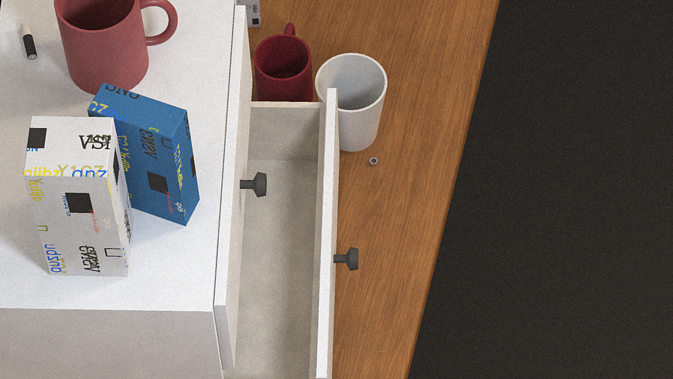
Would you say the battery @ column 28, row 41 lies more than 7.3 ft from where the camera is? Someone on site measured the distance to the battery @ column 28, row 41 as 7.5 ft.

yes

